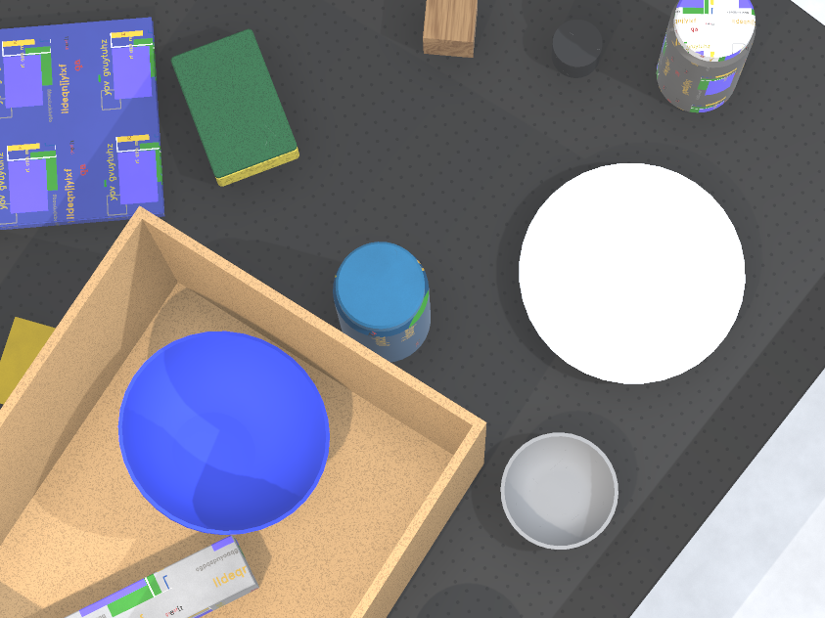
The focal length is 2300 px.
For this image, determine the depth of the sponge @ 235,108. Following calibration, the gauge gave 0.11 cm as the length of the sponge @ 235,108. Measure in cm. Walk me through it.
0.11 cm can't be right, so I'll go by the picture.
True span ≈ 11.5 cm
Endpoints: (211, 43), (260, 172)
Span in the image = √((260 - 211)² + (172 - 43)²) = 138 px
Distance = focal length · true span / span in the image = 2300 · 11.5 / 138 = 191.7 cm
